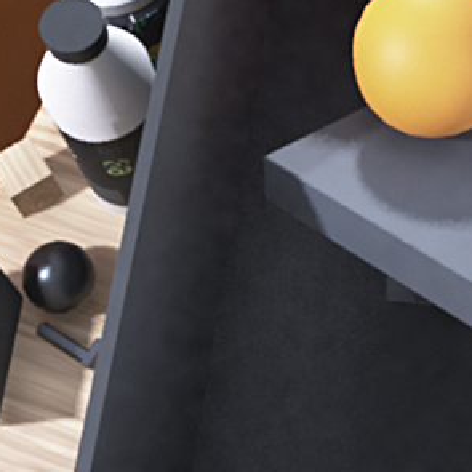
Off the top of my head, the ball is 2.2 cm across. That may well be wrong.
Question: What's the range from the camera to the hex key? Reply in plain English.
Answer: The hex key is at a depth of 76.2 cm.

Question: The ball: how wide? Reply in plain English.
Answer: Edge to edge, the ball spans 3.8 cm.

